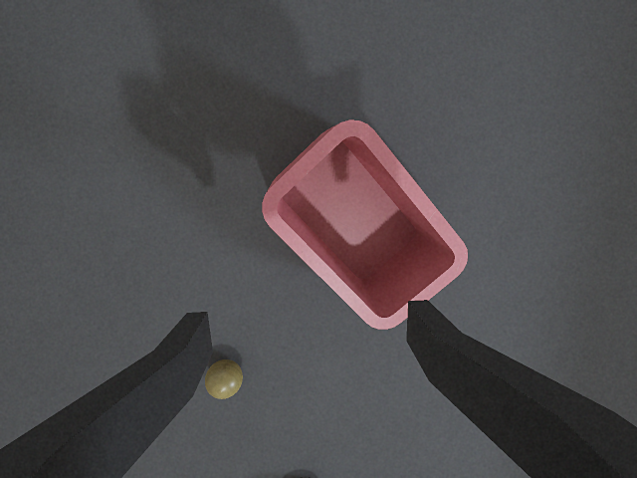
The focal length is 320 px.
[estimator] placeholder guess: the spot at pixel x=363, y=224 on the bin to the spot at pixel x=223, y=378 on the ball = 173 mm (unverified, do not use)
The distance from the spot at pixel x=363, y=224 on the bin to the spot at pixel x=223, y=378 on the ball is 156 mm.
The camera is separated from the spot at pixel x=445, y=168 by 232 mm.
